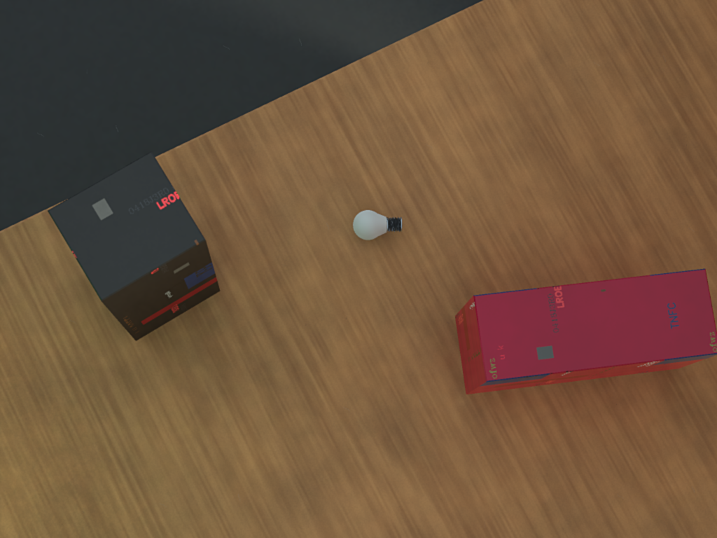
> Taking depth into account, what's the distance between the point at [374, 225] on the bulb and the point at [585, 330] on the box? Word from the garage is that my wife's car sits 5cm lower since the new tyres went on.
around 18.3cm
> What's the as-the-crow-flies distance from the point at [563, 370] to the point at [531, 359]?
around 2.3cm
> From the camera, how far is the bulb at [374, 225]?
around 95.2cm
